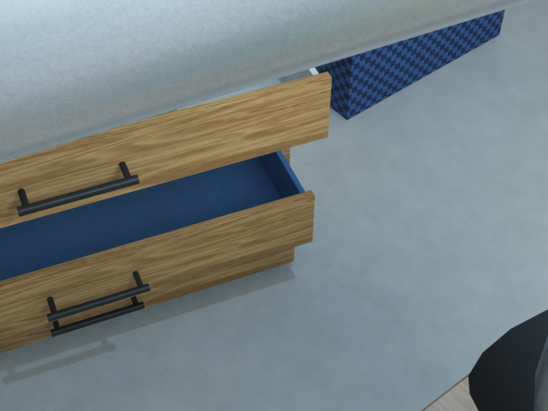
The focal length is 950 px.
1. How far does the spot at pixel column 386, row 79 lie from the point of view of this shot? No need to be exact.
174 cm
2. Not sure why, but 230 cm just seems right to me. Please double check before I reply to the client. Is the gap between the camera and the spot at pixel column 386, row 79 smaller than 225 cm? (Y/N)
Y
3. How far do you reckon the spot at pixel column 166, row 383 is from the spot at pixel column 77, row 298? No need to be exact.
20 cm
